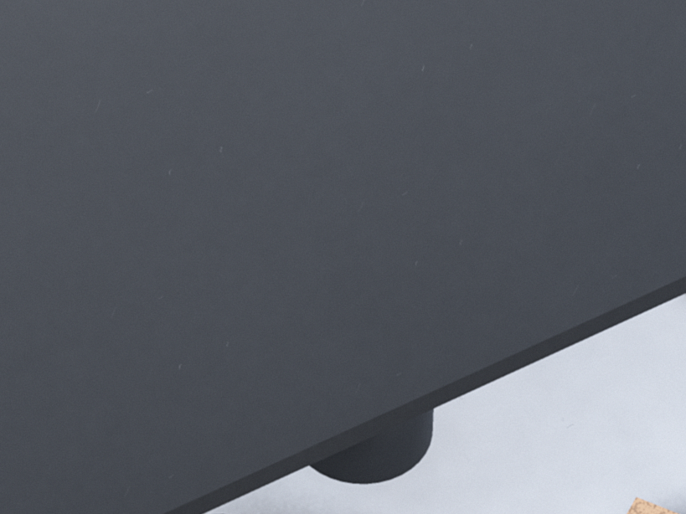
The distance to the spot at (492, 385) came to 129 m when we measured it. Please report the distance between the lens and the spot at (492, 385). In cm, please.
About 129 cm, going by the photo. Is 129 m a typo?
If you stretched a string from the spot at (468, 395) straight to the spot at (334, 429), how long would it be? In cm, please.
21.7 cm
